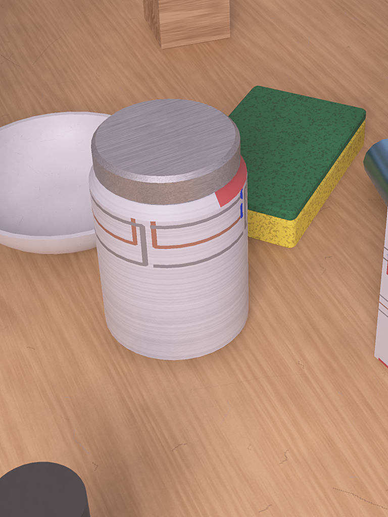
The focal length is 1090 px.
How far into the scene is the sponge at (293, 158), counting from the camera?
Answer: 60.4 centimeters.
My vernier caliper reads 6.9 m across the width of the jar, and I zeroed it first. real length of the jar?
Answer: 12.1 centimeters.
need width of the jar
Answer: That 6.9 m doesn't fit this picture. I'd estimate 6.9 centimeters.
